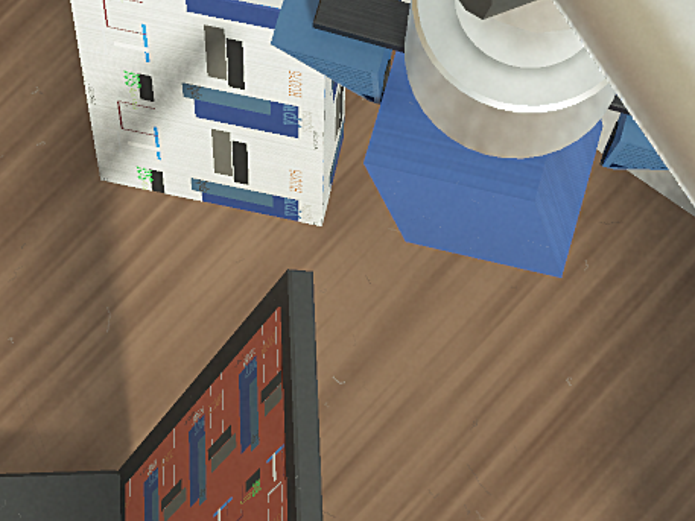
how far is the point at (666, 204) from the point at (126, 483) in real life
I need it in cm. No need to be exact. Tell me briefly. Estimated: 23cm.
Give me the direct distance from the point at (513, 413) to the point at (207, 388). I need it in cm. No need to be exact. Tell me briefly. My estimate is 16cm.
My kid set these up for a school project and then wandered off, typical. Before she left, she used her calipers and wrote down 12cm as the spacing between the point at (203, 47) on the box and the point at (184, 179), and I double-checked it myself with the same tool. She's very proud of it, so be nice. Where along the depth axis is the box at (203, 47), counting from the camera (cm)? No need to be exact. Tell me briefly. Depth: 96cm.
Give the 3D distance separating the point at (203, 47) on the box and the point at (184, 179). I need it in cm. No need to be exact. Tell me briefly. Based on your figure, 12cm.
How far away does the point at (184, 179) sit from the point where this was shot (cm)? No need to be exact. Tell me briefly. It's 107cm away.
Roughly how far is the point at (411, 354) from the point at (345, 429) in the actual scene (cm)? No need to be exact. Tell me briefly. It comes to 4cm.
